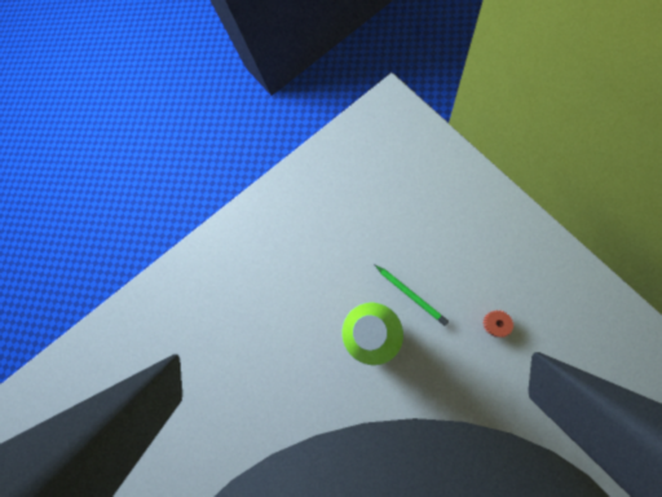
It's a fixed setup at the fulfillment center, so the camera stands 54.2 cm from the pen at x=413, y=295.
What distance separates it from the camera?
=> 54.2 cm
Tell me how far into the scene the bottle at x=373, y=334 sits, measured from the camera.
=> ~34.9 cm
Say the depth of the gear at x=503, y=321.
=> ~50.6 cm
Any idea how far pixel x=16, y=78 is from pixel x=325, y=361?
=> ~249.3 cm
